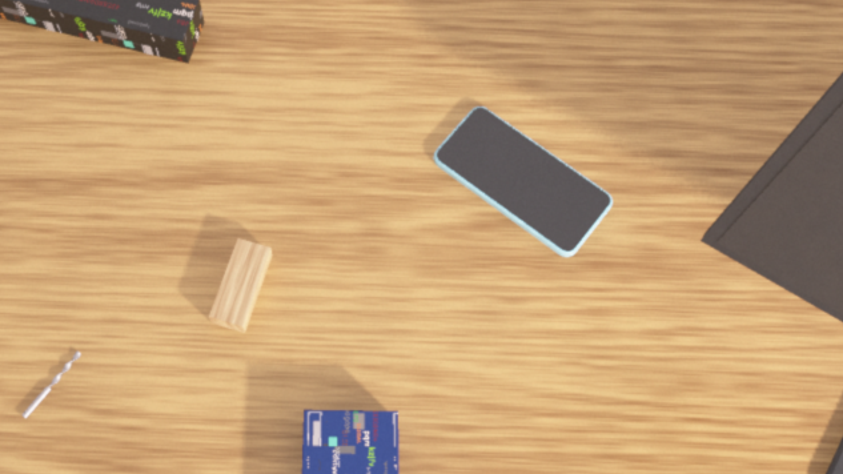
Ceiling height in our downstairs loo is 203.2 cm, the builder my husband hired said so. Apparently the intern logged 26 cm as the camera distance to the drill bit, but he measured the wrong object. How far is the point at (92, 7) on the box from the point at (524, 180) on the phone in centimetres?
I get 40.2 cm.
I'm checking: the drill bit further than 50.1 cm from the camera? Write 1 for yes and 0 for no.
1
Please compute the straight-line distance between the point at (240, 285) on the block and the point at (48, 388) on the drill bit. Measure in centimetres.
Roughly 16.6 cm.
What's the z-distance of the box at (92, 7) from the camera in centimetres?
Roughly 90.4 cm.
